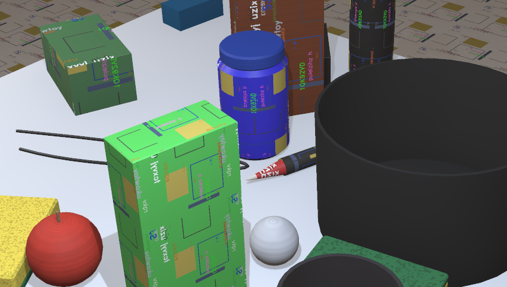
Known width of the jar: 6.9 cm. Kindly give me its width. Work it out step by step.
Real size = 6.9 cm (as stated)
There's nothing to calculate: the width is 6.9 cm.
